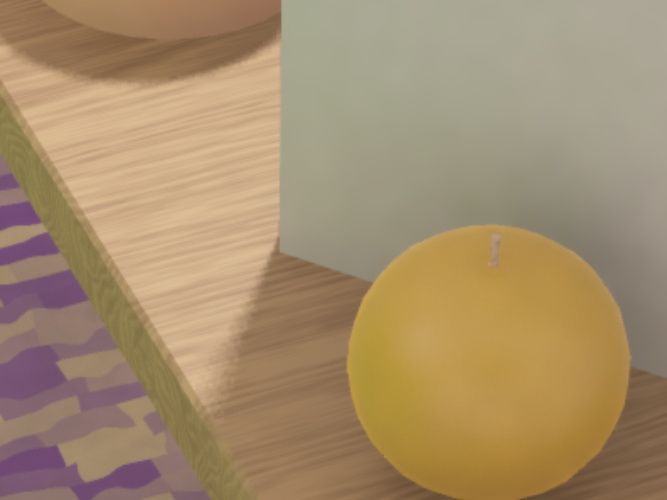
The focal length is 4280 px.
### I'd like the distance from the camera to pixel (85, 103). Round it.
Approx. 134 centimeters.

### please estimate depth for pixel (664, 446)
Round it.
Approx. 122 centimeters.

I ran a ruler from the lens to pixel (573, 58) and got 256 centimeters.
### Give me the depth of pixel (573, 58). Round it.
256 centimeters.

